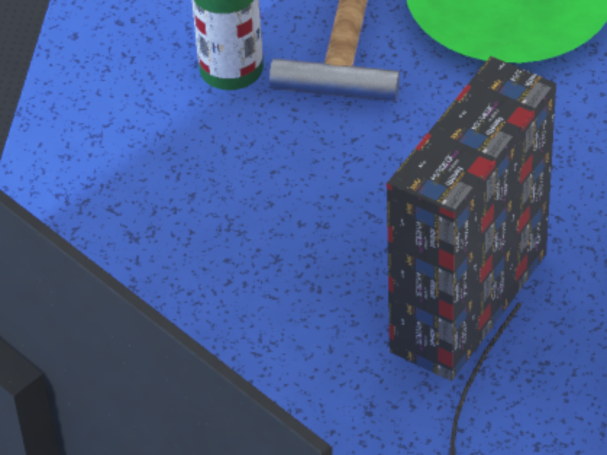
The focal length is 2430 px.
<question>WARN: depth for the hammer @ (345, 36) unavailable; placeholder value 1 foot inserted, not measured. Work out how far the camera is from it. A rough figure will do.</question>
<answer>7 feet</answer>
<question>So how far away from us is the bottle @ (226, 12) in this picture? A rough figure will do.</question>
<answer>7 feet</answer>
